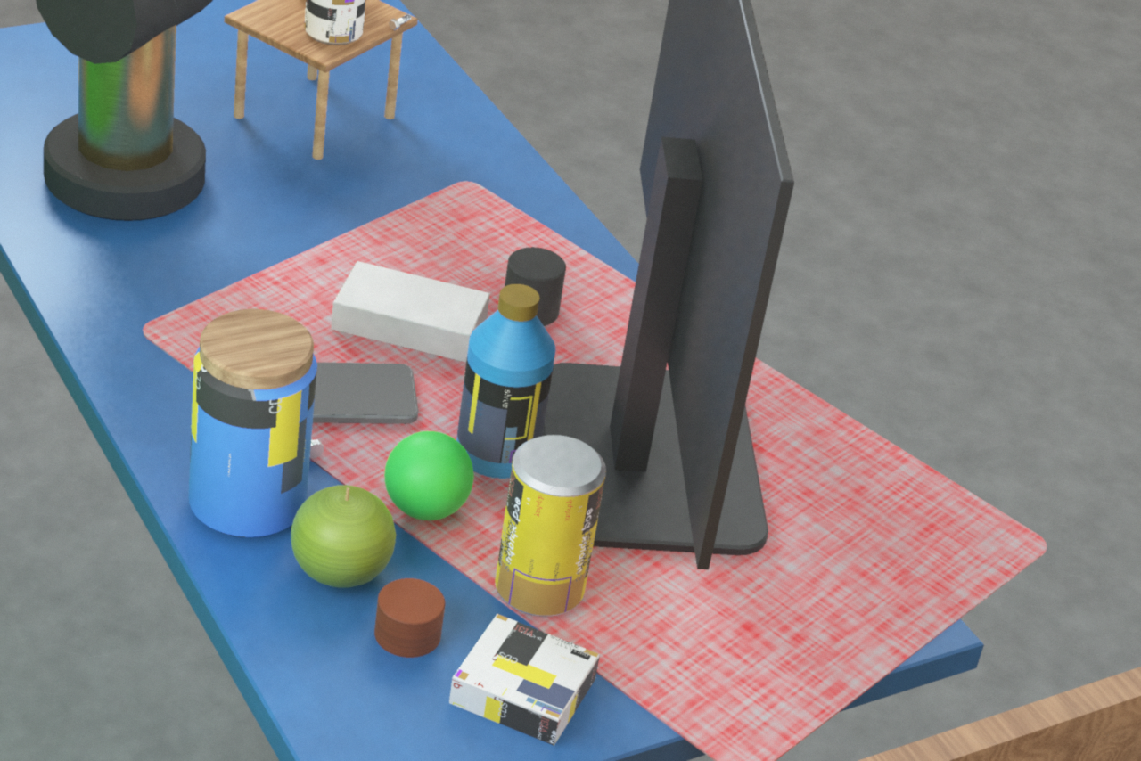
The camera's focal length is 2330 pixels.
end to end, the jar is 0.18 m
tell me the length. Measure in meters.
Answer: 0.18 m
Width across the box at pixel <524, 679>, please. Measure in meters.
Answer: 0.09 m
